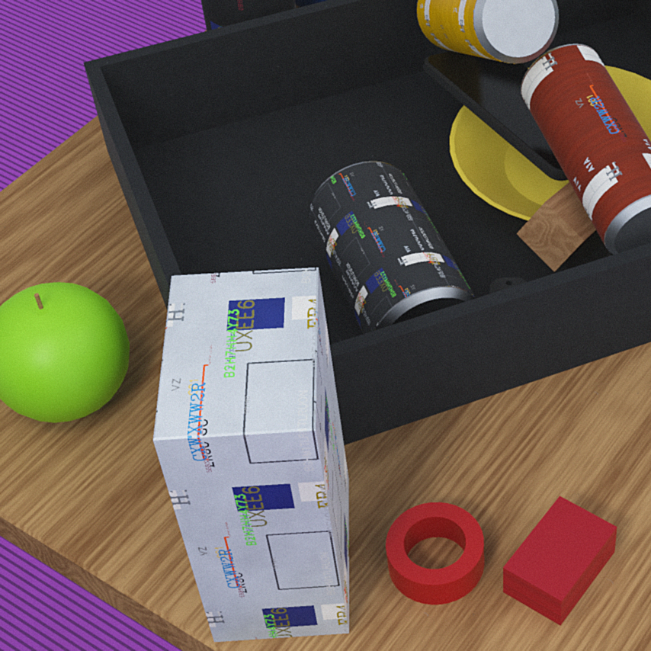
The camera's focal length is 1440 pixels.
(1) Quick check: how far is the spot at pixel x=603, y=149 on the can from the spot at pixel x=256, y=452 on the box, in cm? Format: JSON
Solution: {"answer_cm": 31.2}
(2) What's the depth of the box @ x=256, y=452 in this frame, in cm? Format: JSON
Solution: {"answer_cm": 61.1}
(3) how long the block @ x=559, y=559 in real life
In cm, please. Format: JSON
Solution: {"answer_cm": 5.8}
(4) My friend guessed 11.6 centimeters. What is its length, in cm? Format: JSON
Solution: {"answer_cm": 5.8}
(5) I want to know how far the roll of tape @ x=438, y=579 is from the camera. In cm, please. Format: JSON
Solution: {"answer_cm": 72.5}
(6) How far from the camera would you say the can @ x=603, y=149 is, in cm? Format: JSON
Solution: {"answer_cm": 82.6}
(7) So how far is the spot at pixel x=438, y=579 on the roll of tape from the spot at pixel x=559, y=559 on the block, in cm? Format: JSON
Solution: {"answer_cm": 6.2}
